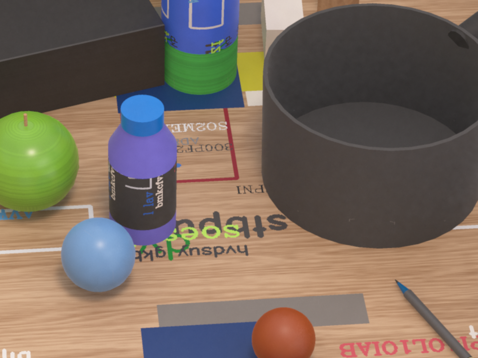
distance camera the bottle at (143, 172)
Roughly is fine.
1.4 m.
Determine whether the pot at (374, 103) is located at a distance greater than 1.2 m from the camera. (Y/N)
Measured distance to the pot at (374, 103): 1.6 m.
Y.
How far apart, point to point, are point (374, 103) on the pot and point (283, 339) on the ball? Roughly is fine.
0.3 m.
